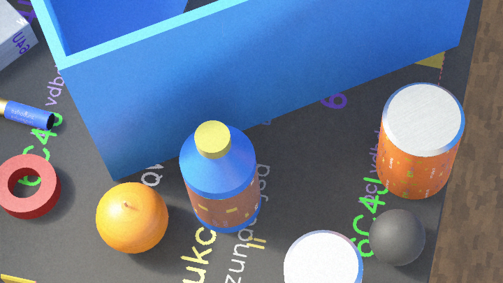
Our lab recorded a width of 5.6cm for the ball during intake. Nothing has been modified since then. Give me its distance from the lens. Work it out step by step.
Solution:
Actual size = 5.6 cm (from the question)
Edges: (369, 237), (425, 237)
Size in pixels = 425 - 369 = 56 px
Focal length ~ 990 px
Distance from the camera = focal length * actual size / size in pixels = 990 * 5.6 / 56 = 99.0 cm
